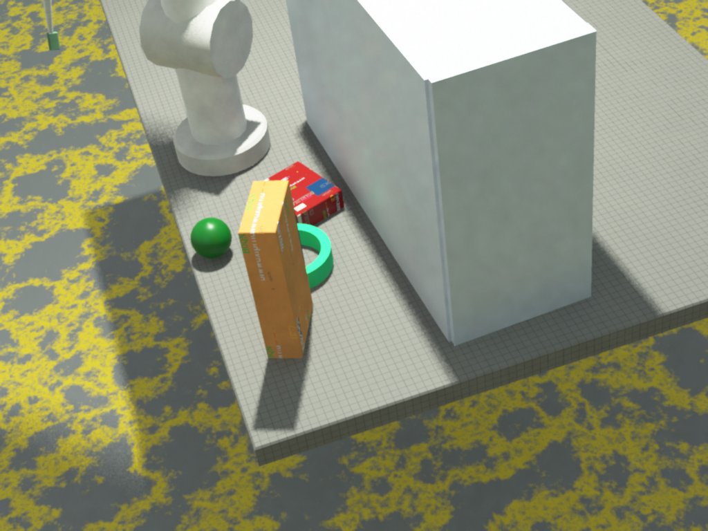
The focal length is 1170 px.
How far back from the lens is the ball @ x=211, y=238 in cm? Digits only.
139.1
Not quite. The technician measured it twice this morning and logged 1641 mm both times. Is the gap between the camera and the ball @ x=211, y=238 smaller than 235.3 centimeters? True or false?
true
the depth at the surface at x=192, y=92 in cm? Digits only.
176.2
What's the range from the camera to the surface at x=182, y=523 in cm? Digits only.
235.4
